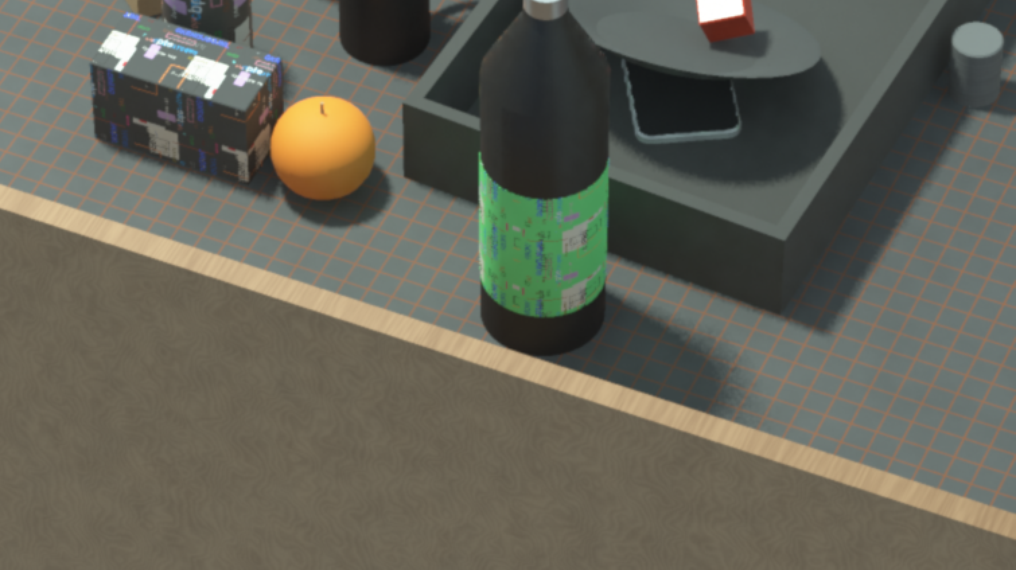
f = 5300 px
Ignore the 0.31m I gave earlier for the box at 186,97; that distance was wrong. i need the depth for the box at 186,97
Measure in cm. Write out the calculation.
Real size ~ 14.0 cm
Endpoints: (90, 66), (275, 124)
Size in the image = sqrt((275 - 90)**2 + (124 - 66)**2) = 194 px
Depth = focal length * real size / size in the image = 5300 * 14.0 / 194 = 382.5 cm
